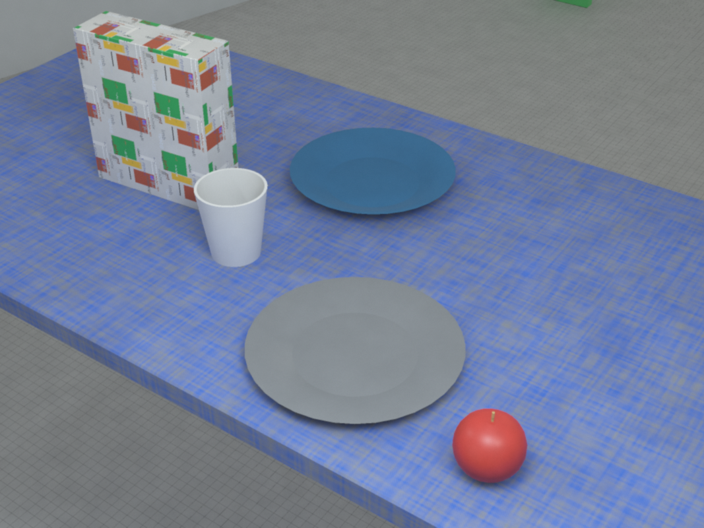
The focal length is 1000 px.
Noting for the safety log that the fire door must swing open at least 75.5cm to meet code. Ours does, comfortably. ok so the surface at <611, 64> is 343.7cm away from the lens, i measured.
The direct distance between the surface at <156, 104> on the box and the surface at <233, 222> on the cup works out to 18.6cm.
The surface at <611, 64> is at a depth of 343.7cm.
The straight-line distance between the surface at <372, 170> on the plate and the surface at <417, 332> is 32.4cm.
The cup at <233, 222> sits 107.8cm from the camera.
